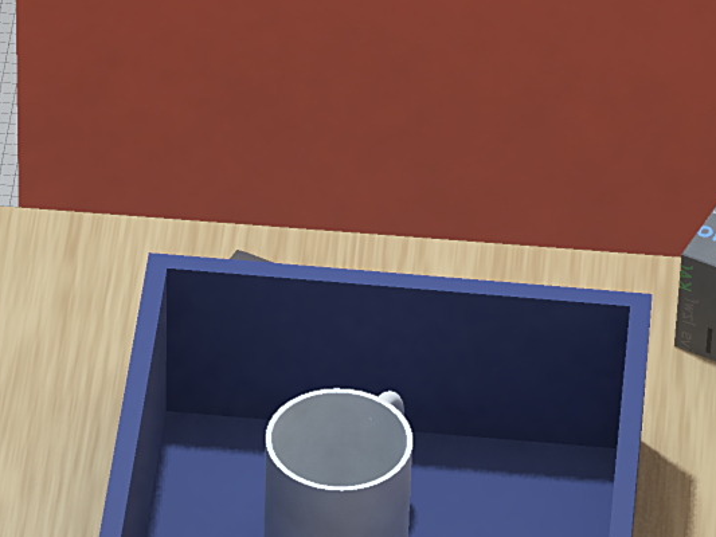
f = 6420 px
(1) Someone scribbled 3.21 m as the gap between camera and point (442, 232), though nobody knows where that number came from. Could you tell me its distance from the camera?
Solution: around 4.43 m
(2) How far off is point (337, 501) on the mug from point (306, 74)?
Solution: around 0.7 m
